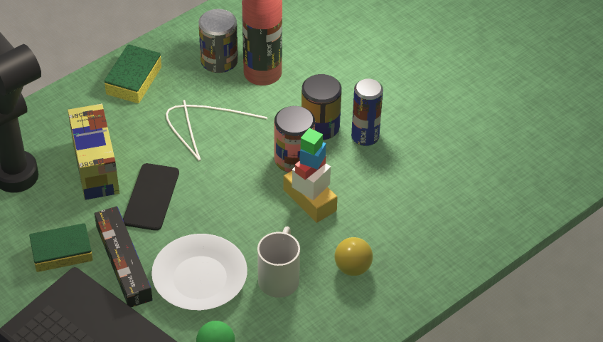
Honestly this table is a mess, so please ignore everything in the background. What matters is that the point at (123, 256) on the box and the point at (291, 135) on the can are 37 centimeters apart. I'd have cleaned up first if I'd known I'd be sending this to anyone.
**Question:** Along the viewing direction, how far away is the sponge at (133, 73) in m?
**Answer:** 2.68

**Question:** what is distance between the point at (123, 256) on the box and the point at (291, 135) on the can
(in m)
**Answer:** 0.37

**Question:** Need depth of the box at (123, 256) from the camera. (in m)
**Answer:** 2.39

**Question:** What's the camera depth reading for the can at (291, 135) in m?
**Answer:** 2.49

